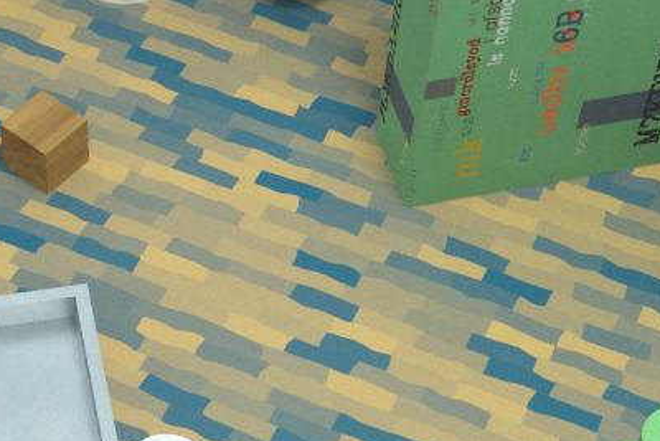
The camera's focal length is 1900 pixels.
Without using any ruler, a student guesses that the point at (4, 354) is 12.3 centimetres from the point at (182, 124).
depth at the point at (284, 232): 95.3 centimetres
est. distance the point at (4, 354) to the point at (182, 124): 17.2 centimetres
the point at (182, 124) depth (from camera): 99.4 centimetres
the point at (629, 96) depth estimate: 94.9 centimetres
